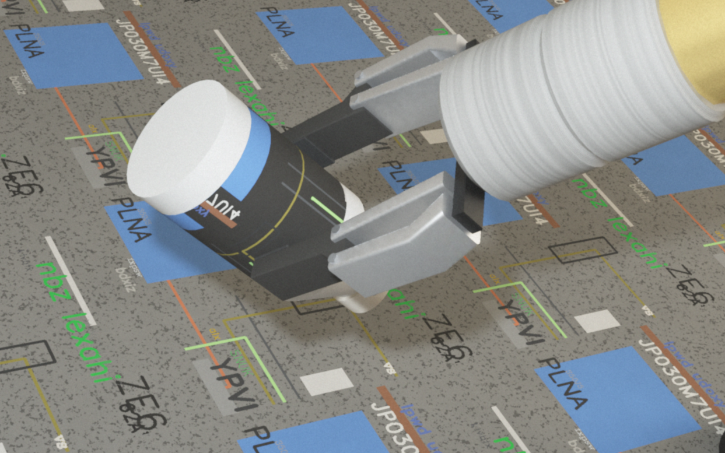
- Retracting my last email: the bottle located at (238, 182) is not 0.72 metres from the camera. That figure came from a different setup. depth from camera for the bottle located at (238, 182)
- 0.615 metres
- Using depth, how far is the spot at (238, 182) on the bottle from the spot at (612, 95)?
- 0.171 metres
